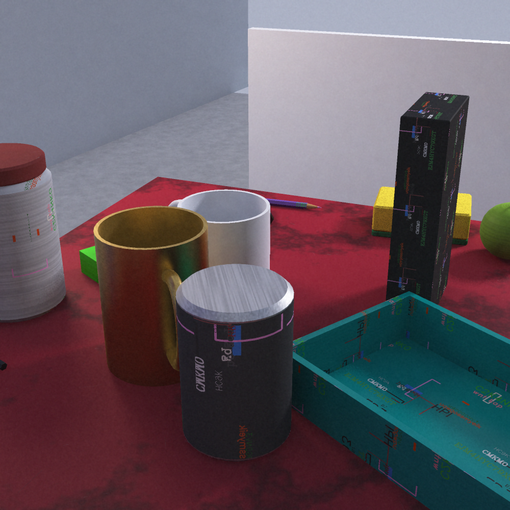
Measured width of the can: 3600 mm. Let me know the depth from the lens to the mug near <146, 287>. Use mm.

Around 522 mm

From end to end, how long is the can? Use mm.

Around 126 mm

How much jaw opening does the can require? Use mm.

About 71 mm, going by the photo. Is 3600 mm a typo?

